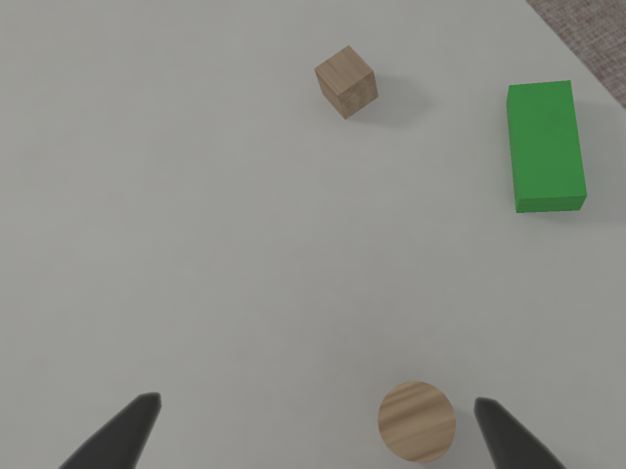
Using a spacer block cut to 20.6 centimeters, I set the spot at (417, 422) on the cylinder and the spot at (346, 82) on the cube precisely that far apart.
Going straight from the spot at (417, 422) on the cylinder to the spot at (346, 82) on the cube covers 20.6 centimeters.
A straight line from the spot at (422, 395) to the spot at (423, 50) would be 23.7 centimeters long.
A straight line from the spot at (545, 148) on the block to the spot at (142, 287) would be 25.4 centimeters long.
